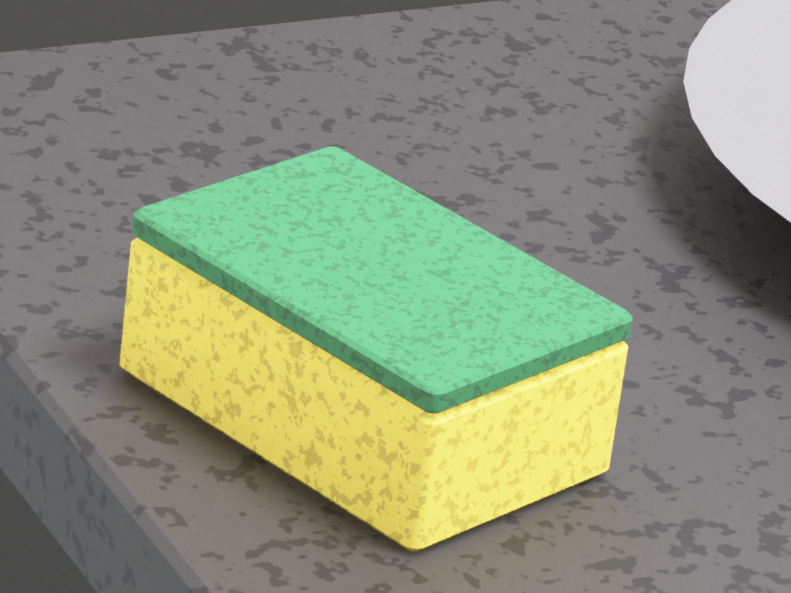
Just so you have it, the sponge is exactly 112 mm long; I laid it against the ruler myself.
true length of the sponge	112 mm
